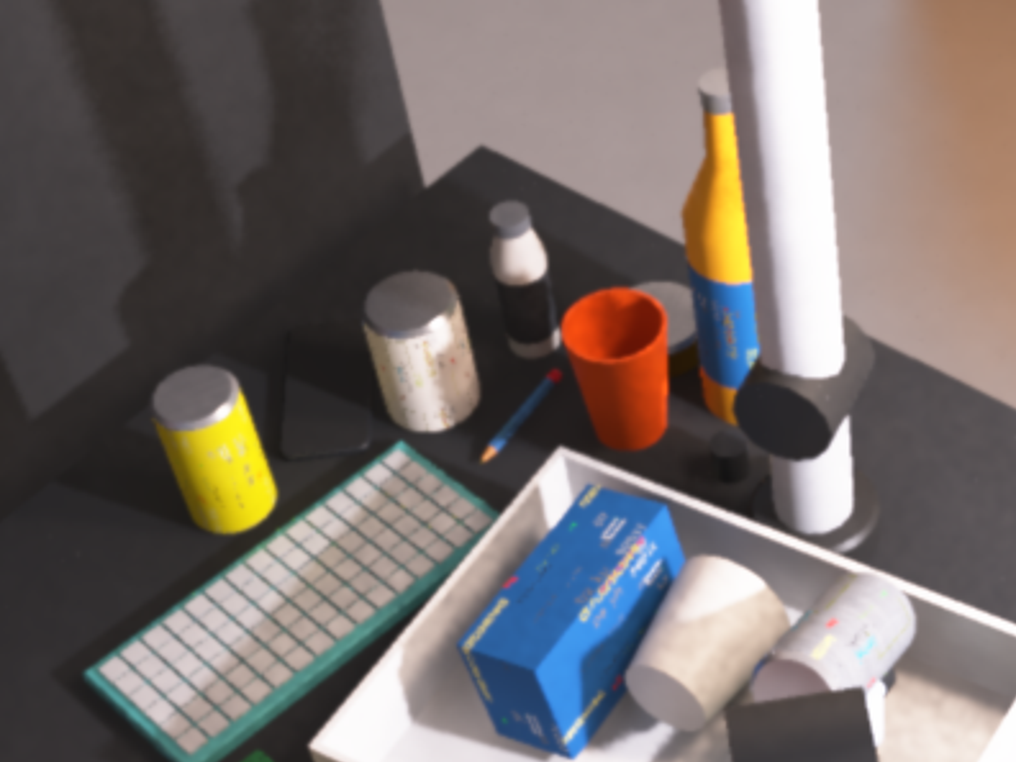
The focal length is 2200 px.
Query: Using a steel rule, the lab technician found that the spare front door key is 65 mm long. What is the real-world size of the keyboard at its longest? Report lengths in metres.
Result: It comes to about 0.3 m.
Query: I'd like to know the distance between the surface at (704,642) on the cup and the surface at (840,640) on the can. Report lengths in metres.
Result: Estimated: 0.12 m.
